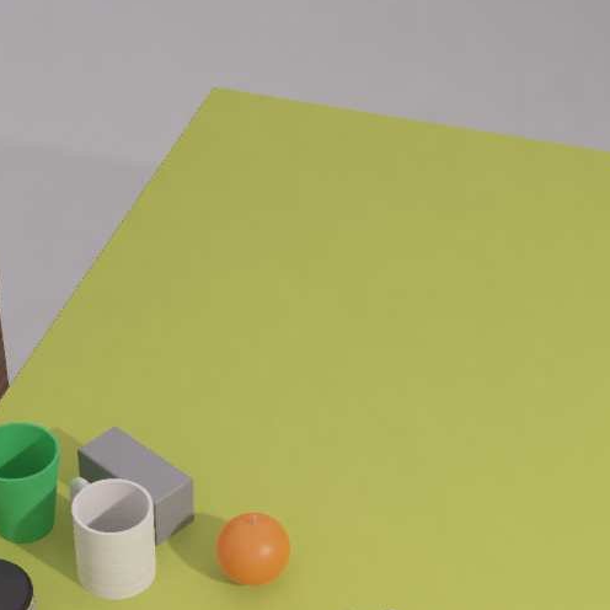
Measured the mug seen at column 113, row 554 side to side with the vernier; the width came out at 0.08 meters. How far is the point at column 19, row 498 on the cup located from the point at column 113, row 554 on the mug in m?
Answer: It comes to 0.12 meters.
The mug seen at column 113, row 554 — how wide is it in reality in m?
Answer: 0.08 meters
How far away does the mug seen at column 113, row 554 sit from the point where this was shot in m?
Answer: The depth is 1.54 meters.
